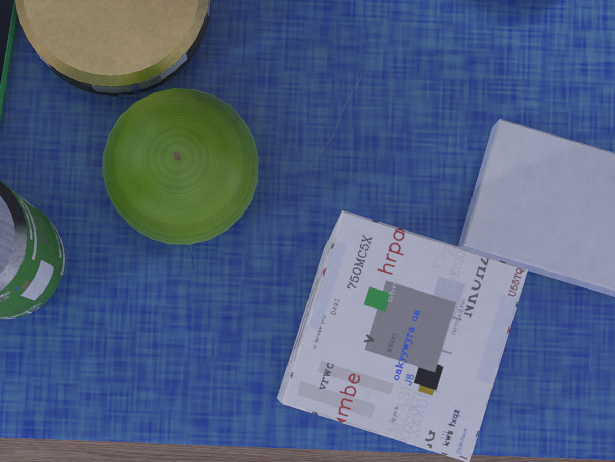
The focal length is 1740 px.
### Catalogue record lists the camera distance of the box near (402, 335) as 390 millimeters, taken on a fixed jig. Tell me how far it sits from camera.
390 millimeters.

